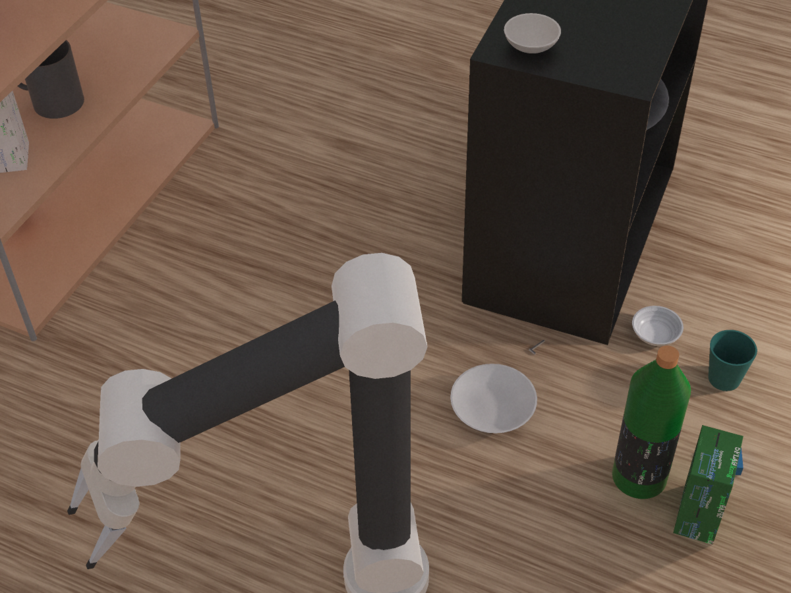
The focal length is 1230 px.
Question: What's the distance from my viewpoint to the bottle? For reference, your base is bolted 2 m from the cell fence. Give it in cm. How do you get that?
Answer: Physical span ≈ 8.6 cm
Edges: (623, 414), (681, 429)
Span in pixels = √((681 − 623)² + (429 − 414)²) = 60 px
Distance from the camera = focal length × physical span ÷ span in pixels = 1230 × 8.6 ÷ 60 = 176.3 cm
